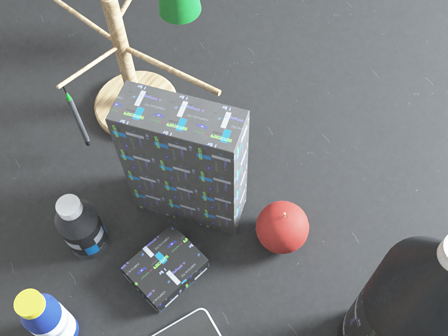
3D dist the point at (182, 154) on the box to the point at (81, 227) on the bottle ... 170mm
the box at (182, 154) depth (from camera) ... 596mm
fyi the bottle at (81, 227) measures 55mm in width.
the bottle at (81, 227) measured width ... 55mm
